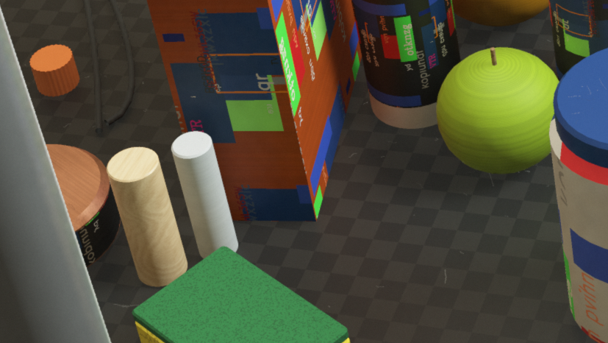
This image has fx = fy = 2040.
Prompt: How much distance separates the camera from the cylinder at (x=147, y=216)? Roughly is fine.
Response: 1.05 m.

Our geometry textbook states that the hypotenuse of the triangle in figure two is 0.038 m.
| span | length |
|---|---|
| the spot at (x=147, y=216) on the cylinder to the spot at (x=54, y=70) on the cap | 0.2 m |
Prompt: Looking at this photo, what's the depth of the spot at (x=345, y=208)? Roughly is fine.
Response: 1.13 m.

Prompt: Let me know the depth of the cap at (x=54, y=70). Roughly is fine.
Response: 1.24 m.

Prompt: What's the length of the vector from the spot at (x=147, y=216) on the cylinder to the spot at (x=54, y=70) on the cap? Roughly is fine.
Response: 0.2 m.

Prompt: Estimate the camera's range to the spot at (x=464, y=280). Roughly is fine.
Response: 1.07 m.

